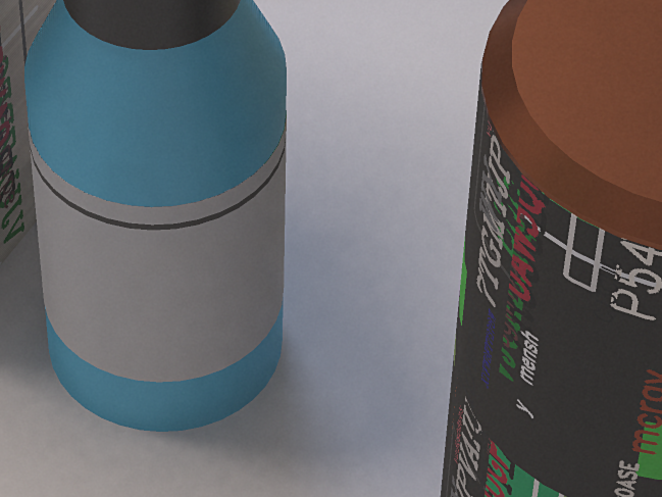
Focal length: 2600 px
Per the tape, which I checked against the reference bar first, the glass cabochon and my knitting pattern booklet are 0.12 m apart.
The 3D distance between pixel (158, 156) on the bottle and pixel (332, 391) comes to 0.08 m.
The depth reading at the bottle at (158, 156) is 0.43 m.
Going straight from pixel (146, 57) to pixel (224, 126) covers 0.02 m.
